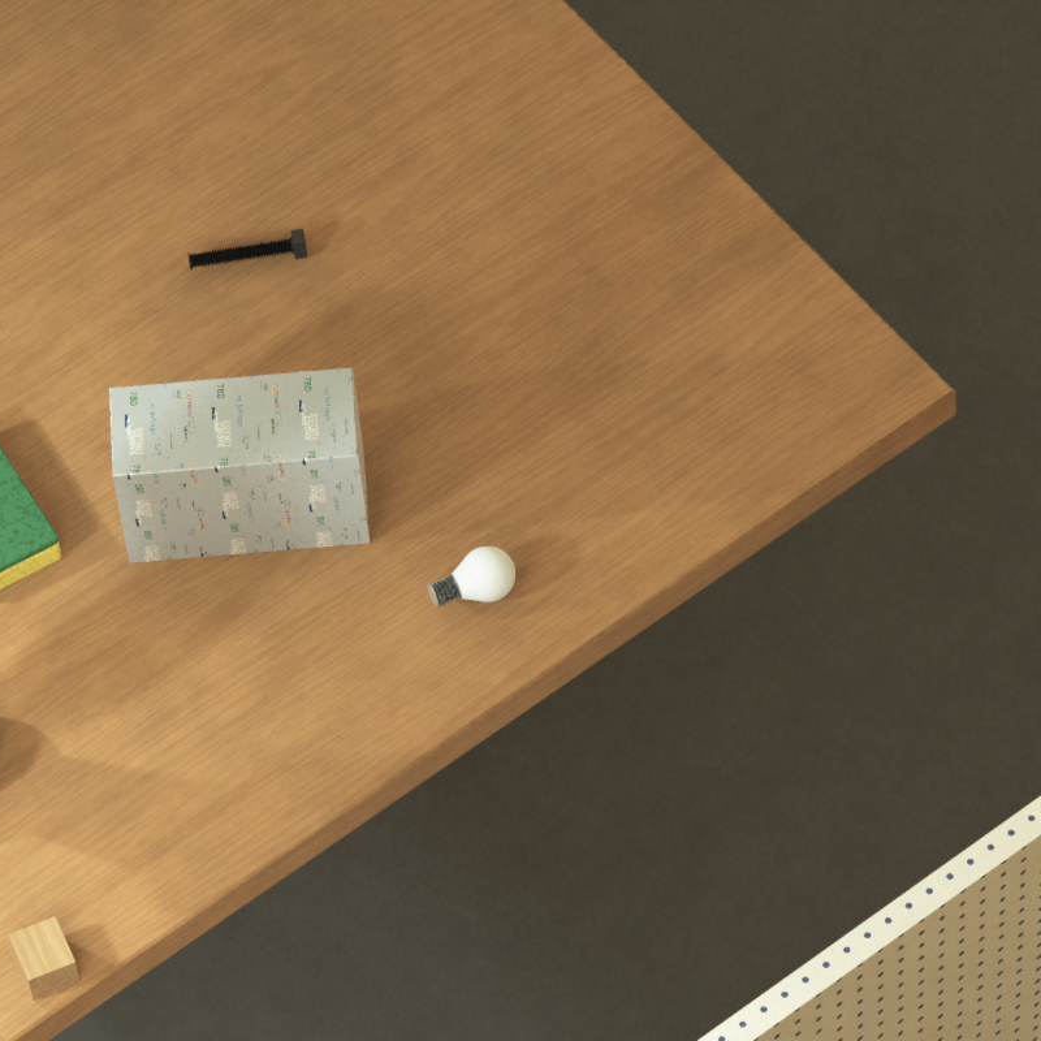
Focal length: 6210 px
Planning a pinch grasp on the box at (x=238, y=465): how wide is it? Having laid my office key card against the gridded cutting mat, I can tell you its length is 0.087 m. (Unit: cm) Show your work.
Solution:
Depth ≈ 386.6 cm
Edge pixels: (114, 475), (363, 455)
Size in pixels = sqrt((363 - 114)^2 + (475 - 455)^2) = 250 px
True size = depth * size in pixels / focal length = 386.6 * 250 / 6210 = 15.6 cm
